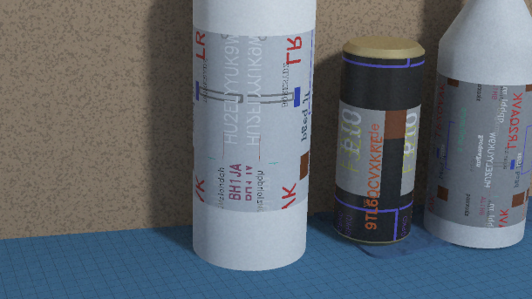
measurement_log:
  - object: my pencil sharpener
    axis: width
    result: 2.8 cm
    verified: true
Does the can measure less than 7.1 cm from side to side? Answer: Yes
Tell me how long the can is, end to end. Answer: Around 13.9 cm long.
